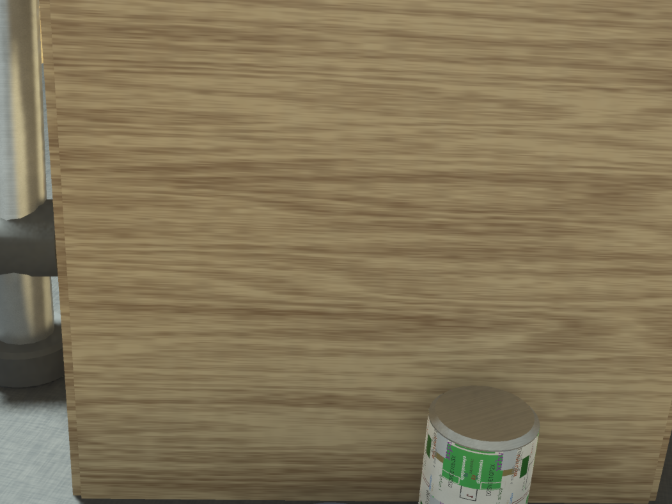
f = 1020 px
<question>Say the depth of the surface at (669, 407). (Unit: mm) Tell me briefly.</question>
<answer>It's about 739 millimetres away.</answer>
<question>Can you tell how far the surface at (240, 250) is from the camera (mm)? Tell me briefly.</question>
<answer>670 millimetres or so.</answer>
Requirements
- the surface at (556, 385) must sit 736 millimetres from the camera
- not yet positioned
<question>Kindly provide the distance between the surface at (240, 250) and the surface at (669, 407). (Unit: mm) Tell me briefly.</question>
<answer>I get 332 millimetres.</answer>
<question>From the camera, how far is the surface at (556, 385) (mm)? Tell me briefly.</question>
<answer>I'd estimate 726 millimetres.</answer>
